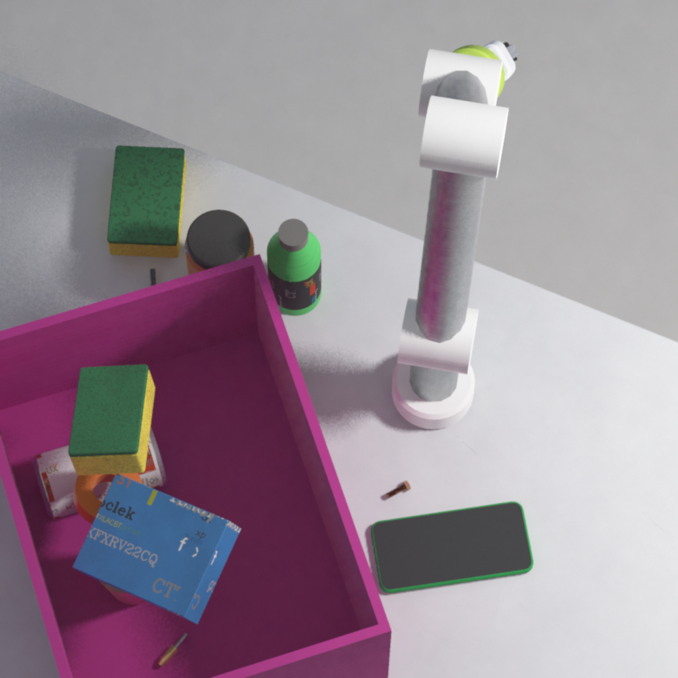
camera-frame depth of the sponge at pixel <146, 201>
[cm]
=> 262 cm
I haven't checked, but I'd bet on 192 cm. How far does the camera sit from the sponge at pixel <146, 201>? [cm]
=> 262 cm
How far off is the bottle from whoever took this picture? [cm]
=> 251 cm
